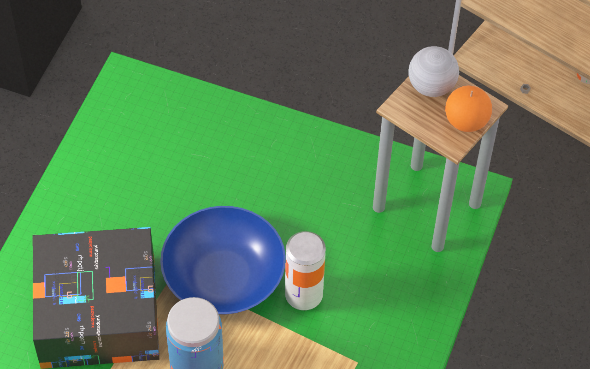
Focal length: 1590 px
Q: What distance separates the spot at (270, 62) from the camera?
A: About 3.58 metres
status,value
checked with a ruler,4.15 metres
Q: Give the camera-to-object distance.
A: 4.15 metres
